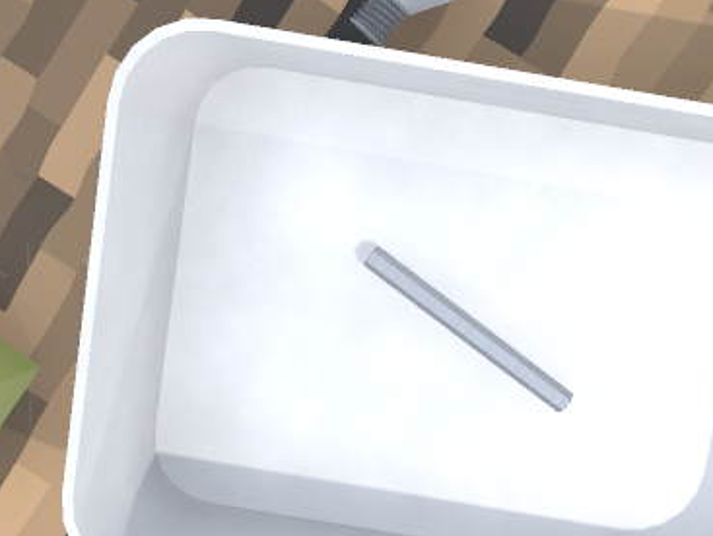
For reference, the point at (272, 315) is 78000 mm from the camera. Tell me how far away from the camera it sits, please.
Roughly 345 mm. The 78000 mm figure must have the wrong number or unit.
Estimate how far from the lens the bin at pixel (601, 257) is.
331 mm.
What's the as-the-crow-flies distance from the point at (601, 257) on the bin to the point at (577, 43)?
72 mm.
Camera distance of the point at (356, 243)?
340 mm.
